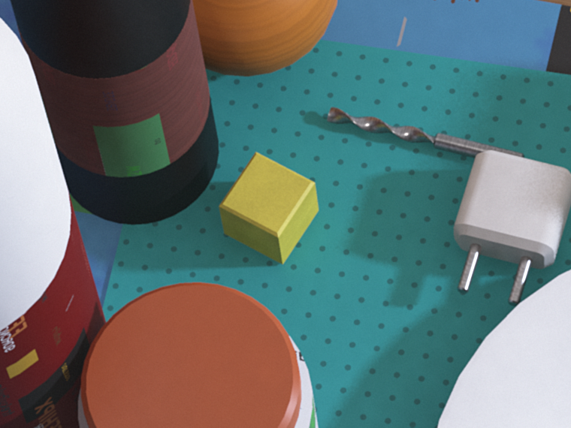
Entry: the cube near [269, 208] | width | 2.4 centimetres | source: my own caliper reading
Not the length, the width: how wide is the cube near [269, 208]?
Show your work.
Real span = 2.4 cm (given)
No estimate is needed, so the answer is 2.4 cm.
